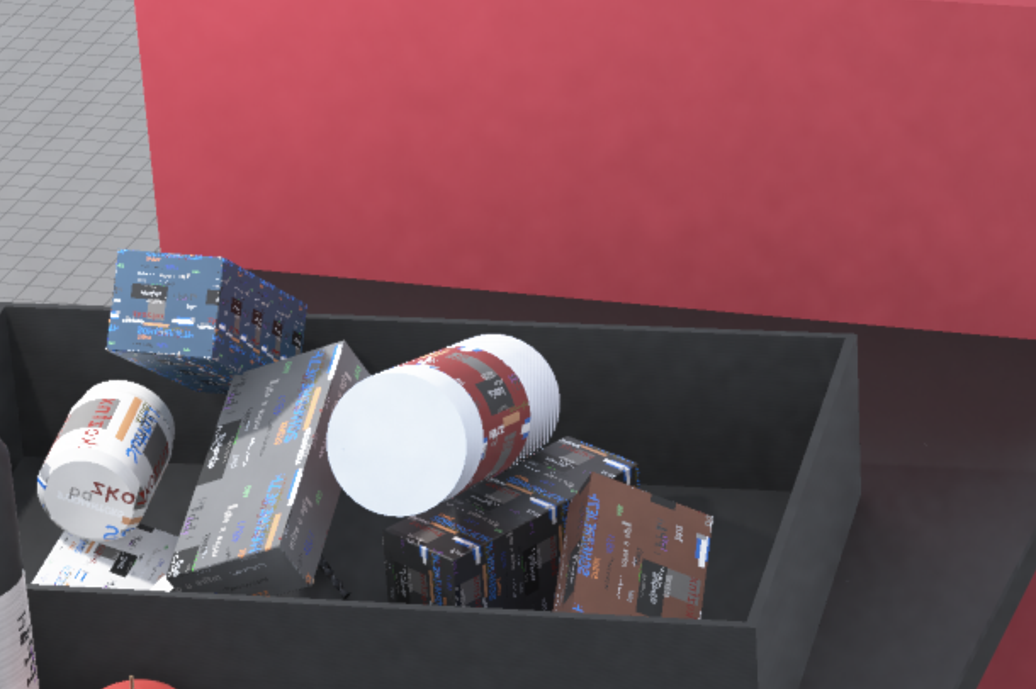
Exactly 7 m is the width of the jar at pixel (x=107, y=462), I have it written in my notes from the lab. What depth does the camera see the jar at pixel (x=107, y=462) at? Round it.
It's about 299cm away.
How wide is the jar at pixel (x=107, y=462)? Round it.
That 7 m doesn't fit this picture. I'd estimate 7cm.
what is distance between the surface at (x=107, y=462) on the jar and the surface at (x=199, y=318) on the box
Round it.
Around 11cm.
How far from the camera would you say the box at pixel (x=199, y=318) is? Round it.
Close to 296cm.
